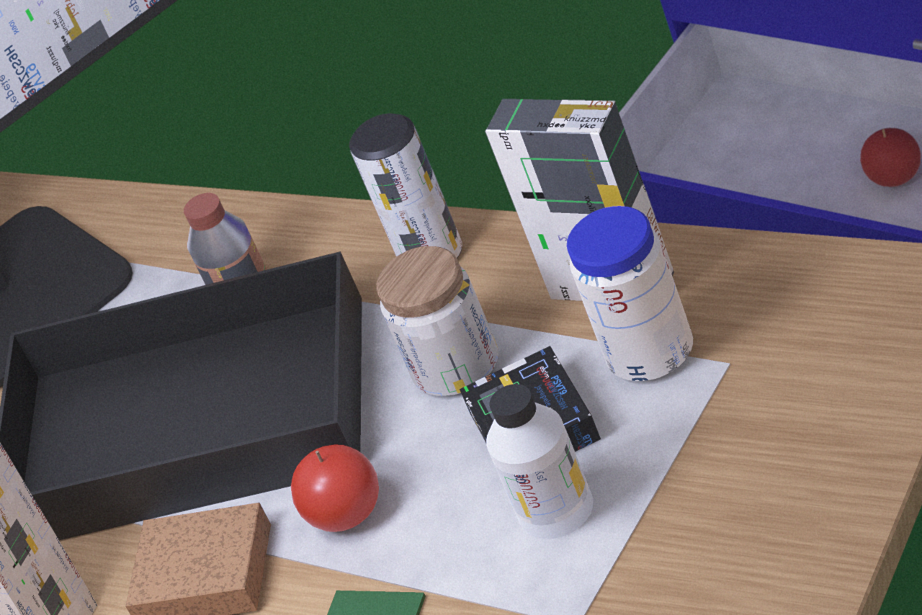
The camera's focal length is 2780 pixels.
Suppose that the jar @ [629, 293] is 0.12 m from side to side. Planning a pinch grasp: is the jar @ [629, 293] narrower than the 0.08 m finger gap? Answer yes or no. no
